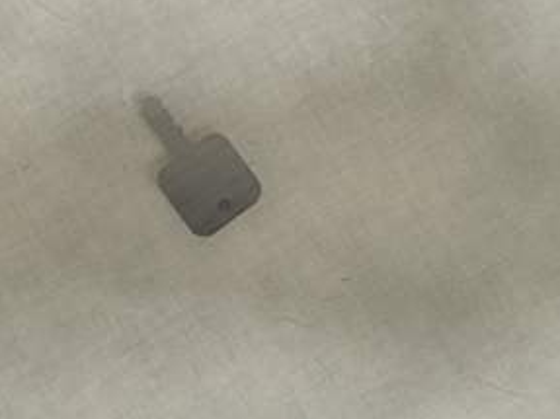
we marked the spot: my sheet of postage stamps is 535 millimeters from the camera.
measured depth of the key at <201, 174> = 200 millimeters.
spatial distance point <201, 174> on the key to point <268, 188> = 20 millimeters.
